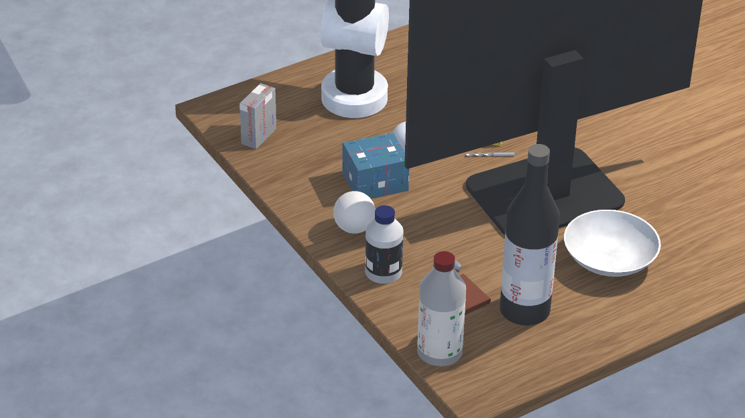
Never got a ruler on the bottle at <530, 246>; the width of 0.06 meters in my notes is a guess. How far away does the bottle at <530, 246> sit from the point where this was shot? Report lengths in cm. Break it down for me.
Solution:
Physical size ~ 7.5 cm
Endpoints: (505, 232), (557, 237)
Apparent size = sqrt((557 - 505)**2 + (237 - 232)**2) = 52 px
Focal length ~ 1780 px
Depth = focal length * physical size / apparent size = 1780 * 7.5 / 52 = 256.7 cm
